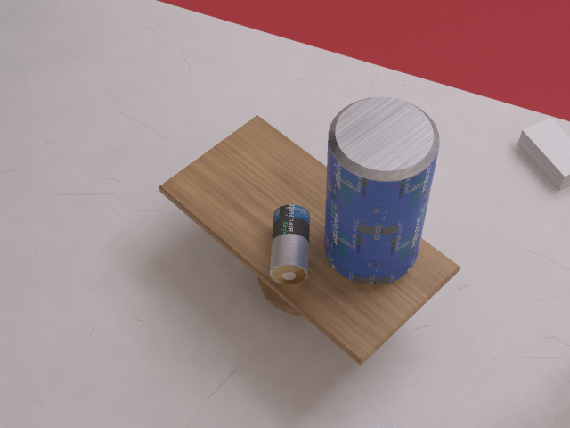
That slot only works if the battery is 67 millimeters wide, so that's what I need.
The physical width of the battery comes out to 25 millimeters.
